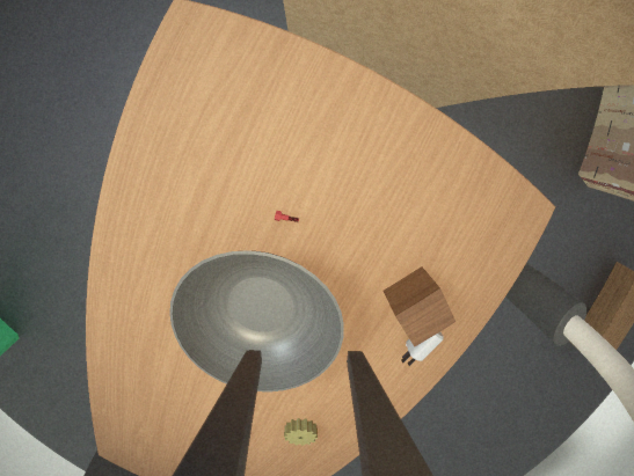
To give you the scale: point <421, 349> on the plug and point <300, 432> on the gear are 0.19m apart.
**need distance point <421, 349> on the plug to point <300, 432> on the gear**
0.19m

